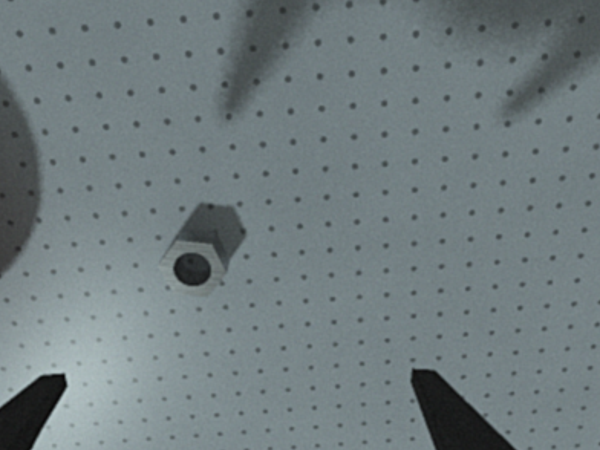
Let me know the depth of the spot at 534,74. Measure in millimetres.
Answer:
138
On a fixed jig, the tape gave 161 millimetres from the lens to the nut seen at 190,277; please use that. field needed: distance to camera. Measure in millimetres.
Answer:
161
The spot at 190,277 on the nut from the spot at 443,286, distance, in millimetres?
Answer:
92
